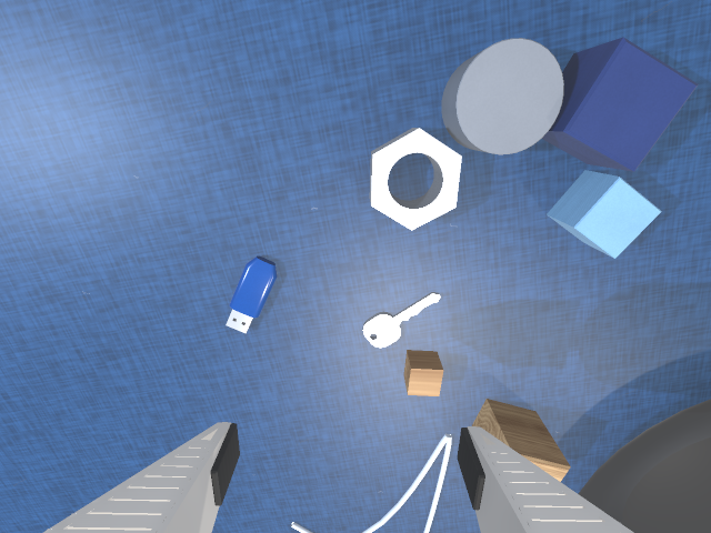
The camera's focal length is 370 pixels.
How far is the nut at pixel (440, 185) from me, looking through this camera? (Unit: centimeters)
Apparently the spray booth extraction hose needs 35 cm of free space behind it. 16.7 cm.
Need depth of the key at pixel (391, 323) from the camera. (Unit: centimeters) 20.8 cm.
